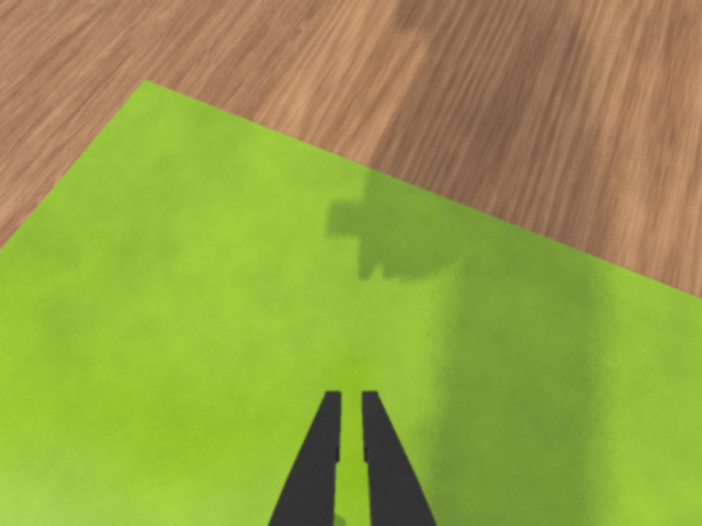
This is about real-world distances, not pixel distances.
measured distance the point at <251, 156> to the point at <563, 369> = 8 inches
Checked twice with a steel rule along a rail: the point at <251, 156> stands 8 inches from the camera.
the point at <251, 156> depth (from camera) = 8 inches
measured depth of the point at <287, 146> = 8 inches
